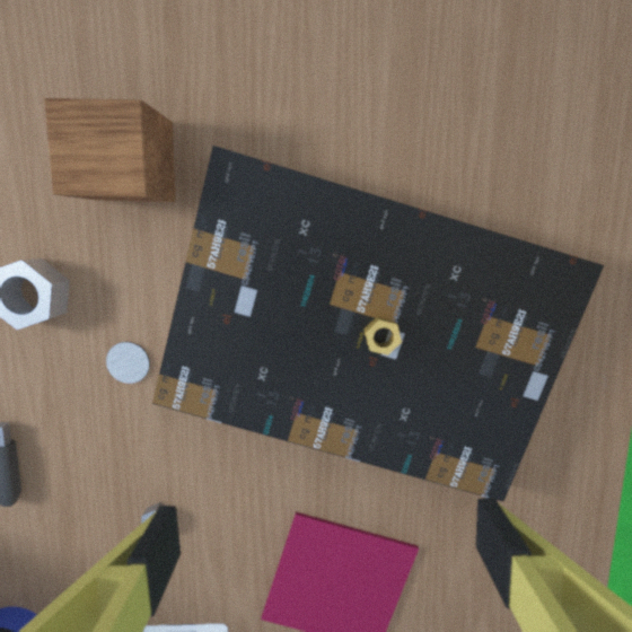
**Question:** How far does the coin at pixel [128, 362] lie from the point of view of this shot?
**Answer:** ~9.8 inches.

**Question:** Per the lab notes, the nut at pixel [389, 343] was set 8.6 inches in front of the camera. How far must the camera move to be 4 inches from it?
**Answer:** 4.6 inches.

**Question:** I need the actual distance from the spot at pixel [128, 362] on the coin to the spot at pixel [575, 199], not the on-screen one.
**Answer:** ~10.2 inches.

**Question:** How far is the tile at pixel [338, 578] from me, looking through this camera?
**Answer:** ~10.8 inches.

